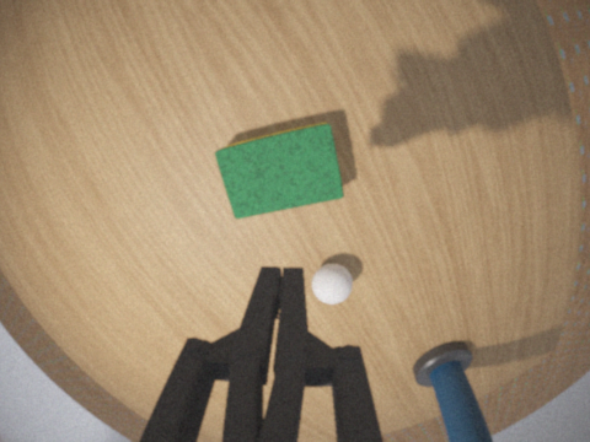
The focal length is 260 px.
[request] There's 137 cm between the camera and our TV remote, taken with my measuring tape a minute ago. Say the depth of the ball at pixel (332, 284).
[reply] Approximately 21 cm.
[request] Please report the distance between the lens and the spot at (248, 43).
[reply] Approximately 17 cm.
